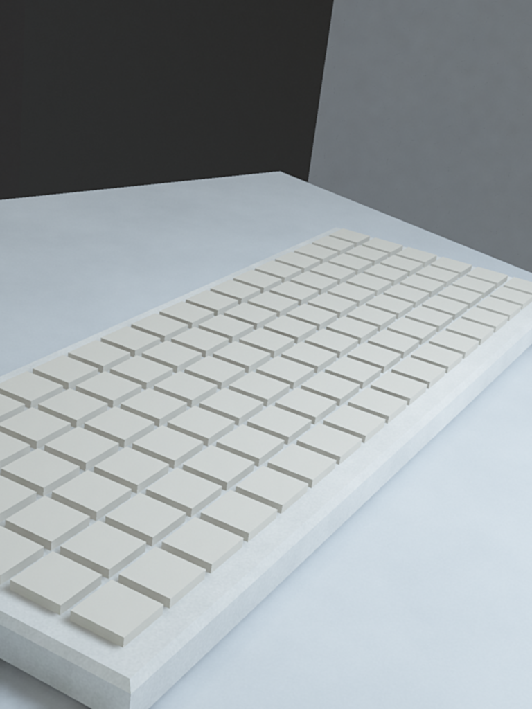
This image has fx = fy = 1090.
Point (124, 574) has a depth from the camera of 0.28m.
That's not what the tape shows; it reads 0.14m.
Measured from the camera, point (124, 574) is 0.14m away.
